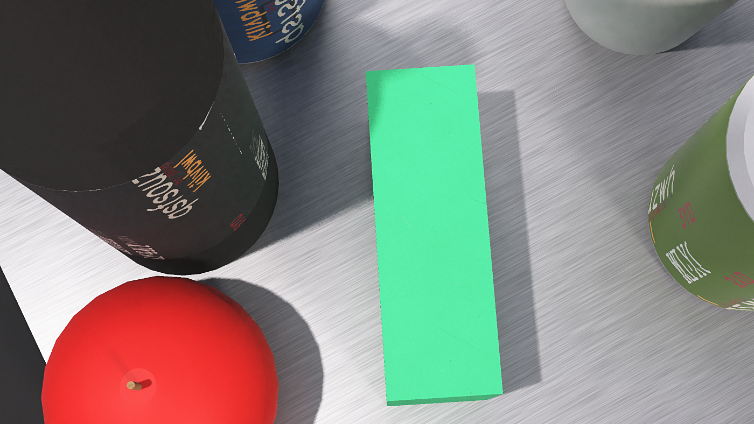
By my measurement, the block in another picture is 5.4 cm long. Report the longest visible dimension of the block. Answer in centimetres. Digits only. 11.8
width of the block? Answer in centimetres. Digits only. 3.9
